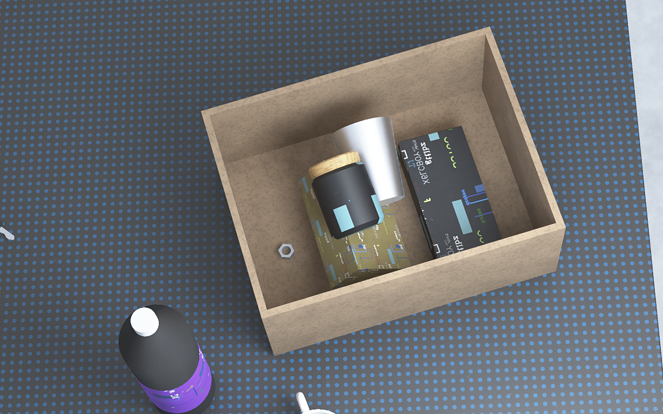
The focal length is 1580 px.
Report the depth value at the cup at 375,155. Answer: I'd estimate 2.07m.
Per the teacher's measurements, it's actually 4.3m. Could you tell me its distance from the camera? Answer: That's given as 4.3m.
